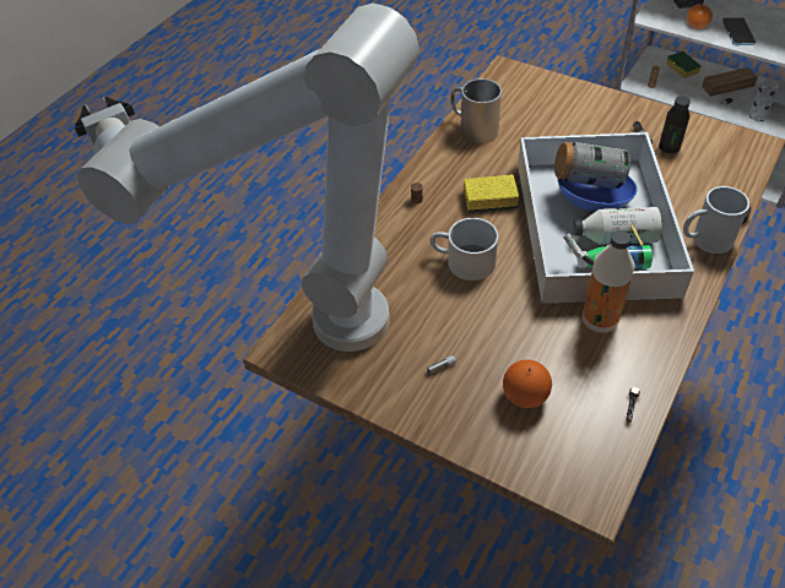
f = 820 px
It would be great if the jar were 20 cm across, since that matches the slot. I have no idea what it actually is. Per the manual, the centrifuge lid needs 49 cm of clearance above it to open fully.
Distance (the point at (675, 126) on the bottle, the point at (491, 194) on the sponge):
42 cm
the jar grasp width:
7 cm
